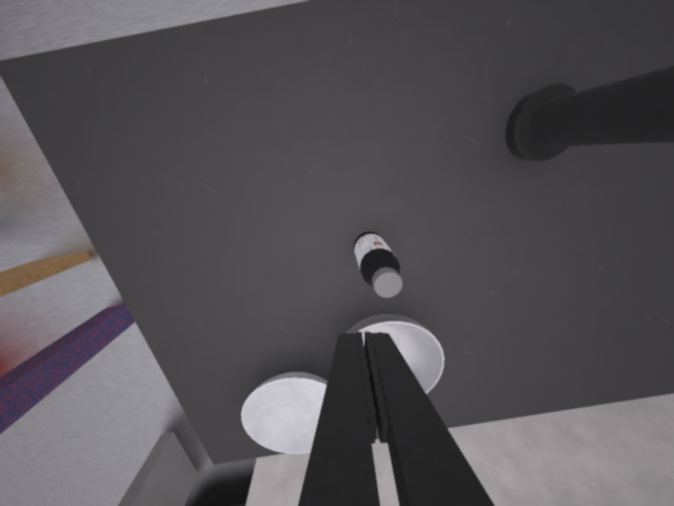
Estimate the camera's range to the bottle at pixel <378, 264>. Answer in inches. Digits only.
10.8

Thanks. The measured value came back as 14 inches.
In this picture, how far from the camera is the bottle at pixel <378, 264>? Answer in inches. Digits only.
14

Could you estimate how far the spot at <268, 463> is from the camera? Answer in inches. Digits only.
38.3

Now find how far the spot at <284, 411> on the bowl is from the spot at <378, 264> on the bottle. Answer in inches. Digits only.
20.4

